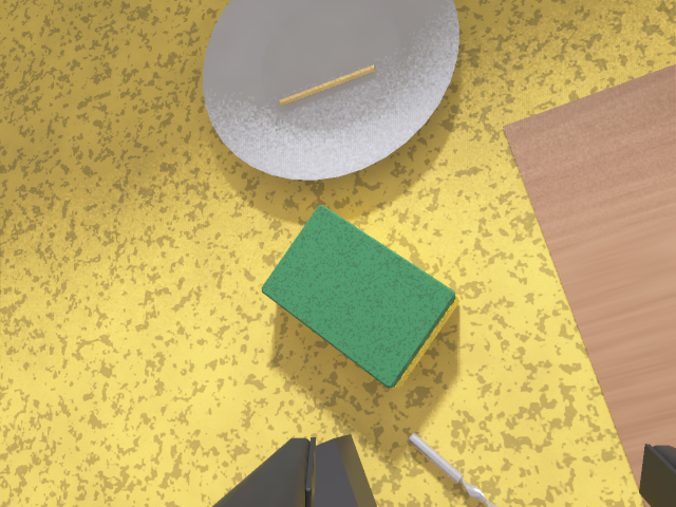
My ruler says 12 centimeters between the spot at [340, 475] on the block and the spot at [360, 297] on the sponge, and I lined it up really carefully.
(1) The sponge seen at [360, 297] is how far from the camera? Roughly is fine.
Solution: Depth: 42 centimeters.
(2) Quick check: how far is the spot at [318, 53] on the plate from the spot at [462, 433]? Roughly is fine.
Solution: Straight line: 33 centimeters.
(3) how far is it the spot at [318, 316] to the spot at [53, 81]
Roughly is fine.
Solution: I get 39 centimeters.
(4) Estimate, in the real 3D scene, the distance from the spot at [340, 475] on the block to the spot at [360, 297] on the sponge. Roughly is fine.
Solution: Based on your figure, 12 centimeters.
